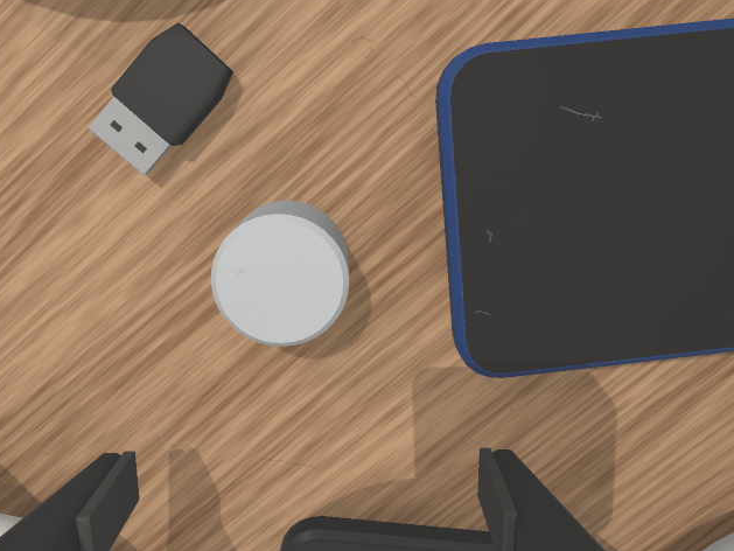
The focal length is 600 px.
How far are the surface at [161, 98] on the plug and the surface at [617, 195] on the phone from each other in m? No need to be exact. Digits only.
0.1
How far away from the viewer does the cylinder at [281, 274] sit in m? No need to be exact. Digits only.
0.12
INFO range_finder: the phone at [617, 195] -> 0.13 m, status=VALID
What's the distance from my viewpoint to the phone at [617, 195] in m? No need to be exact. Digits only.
0.13
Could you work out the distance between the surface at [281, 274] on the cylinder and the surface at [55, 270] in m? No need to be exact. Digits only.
0.06
